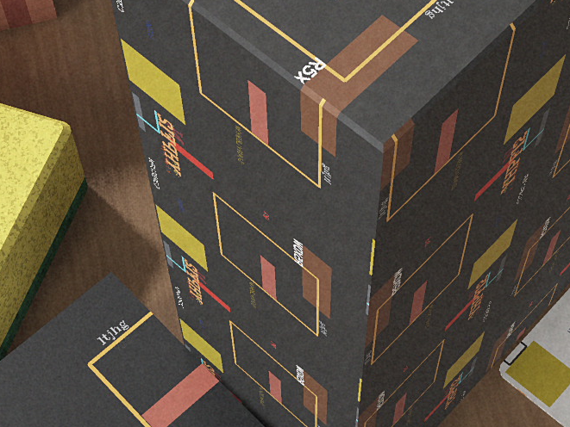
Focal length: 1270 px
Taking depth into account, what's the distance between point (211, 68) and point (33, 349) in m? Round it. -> The distance is about 0.16 m.
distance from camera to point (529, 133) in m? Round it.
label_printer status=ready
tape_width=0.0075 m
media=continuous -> Its depth is about 0.24 m.
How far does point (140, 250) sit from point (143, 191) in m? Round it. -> About 0.02 m, straight-line.
